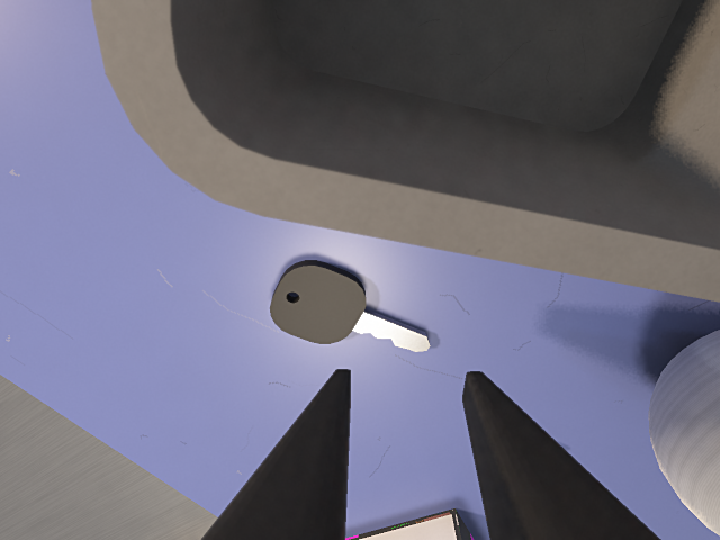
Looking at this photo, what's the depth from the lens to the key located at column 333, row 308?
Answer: approx. 0.139 m
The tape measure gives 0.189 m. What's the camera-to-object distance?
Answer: 0.189 m
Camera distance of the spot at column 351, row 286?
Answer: approx. 0.183 m
